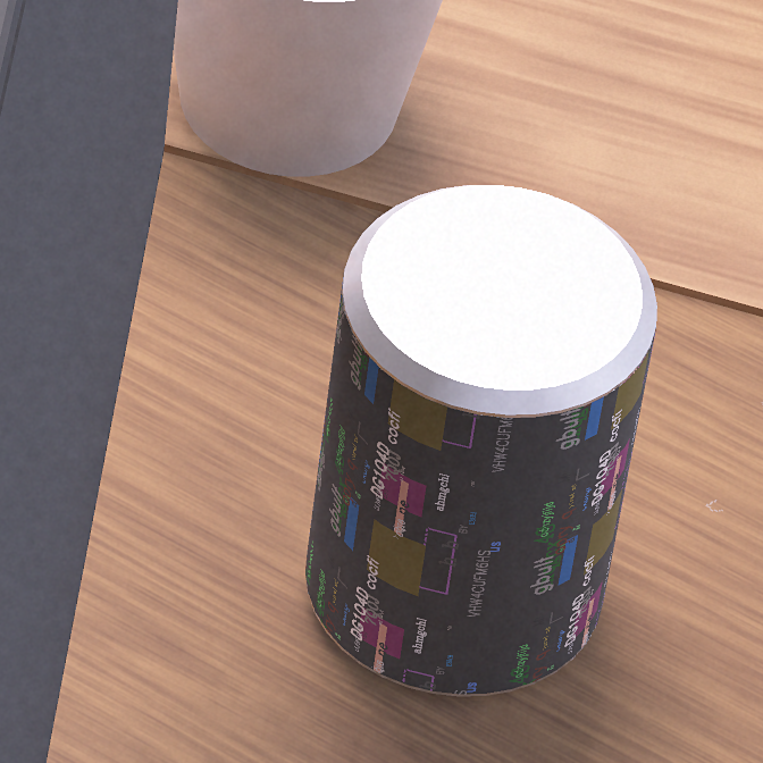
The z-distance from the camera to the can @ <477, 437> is 1.27 m.
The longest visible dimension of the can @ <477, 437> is 0.13 m.
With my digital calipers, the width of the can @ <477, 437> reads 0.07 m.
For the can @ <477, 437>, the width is 0.07 m.
